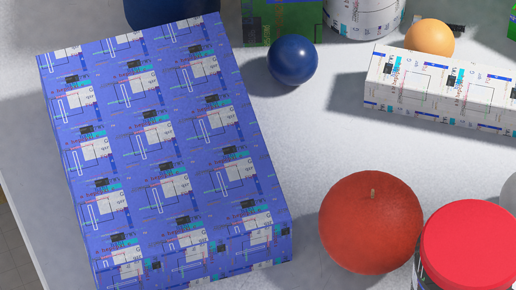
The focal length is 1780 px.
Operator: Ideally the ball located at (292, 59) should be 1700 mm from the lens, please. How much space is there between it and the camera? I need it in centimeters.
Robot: 146 centimeters
